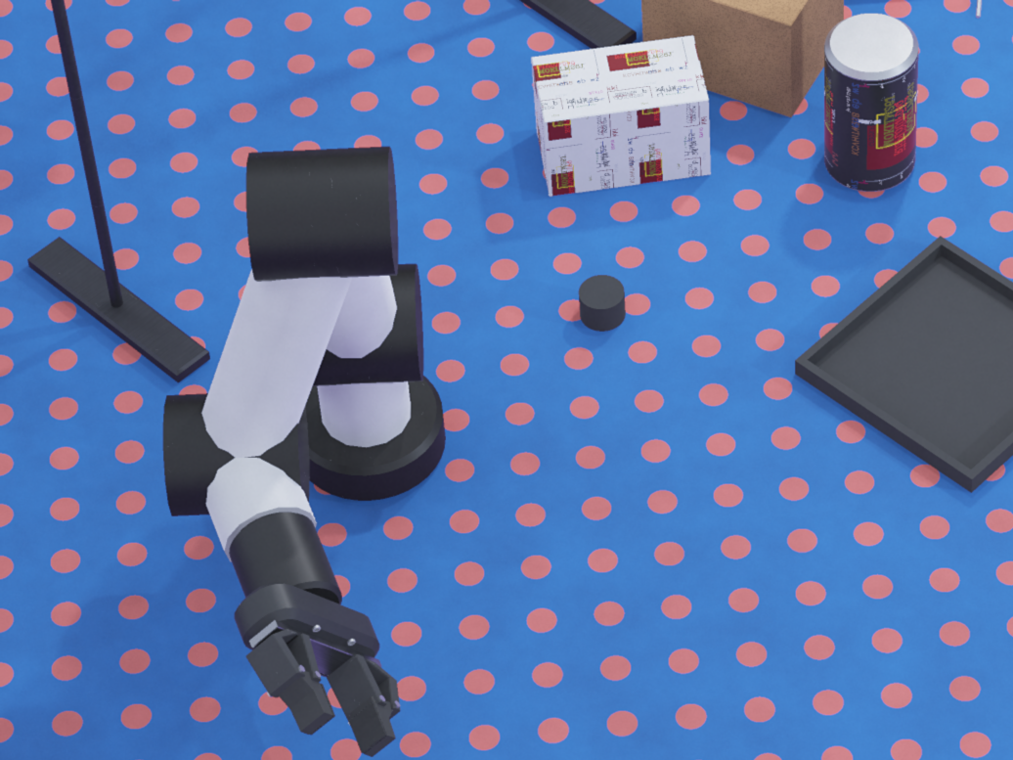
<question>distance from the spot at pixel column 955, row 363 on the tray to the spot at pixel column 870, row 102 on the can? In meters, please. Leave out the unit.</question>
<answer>0.19</answer>
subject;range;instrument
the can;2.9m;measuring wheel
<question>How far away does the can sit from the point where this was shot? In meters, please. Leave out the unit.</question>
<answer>2.9</answer>
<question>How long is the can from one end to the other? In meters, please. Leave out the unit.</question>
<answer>0.13</answer>
